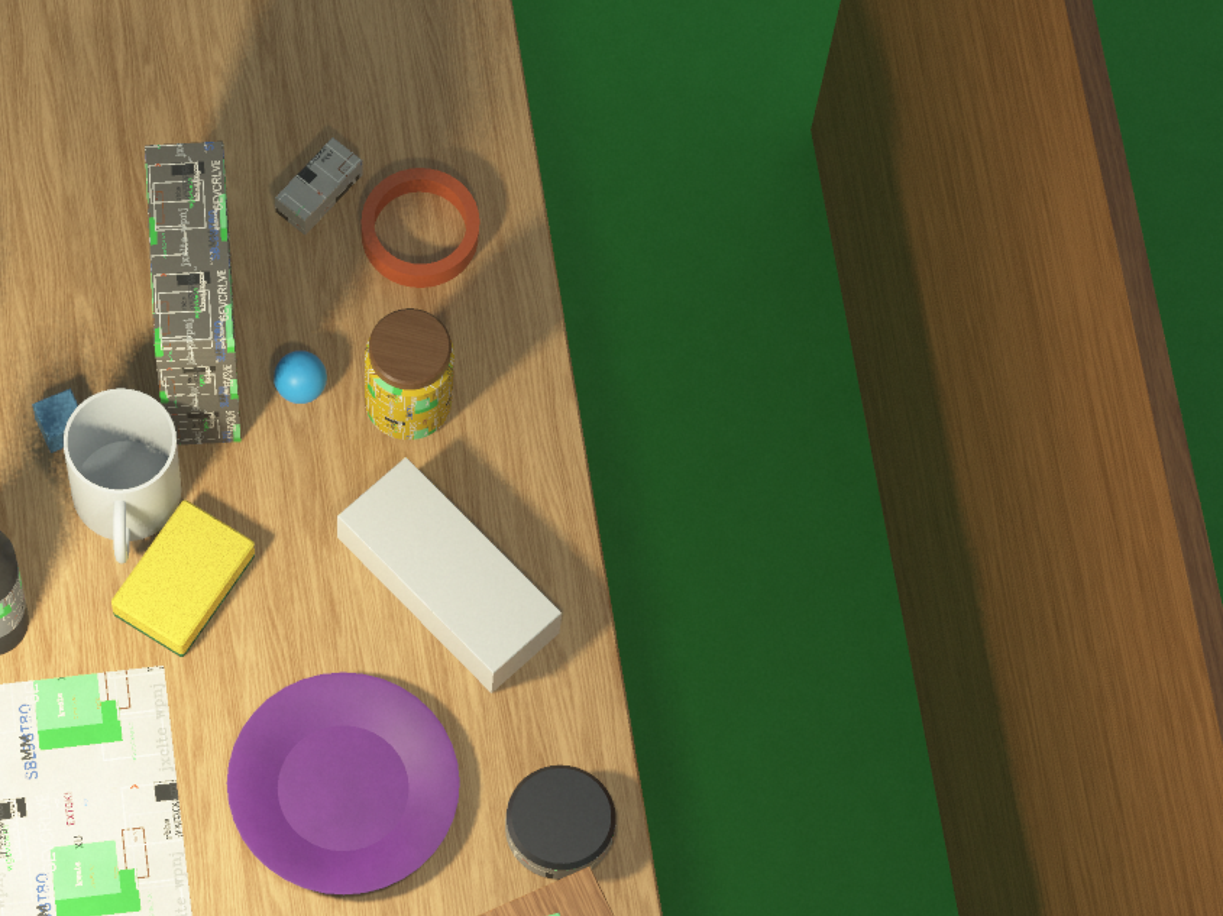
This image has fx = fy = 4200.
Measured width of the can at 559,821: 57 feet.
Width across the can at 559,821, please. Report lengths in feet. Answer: I think there's been a mix-up: it looks like 0.3 feet, not 57 feet.
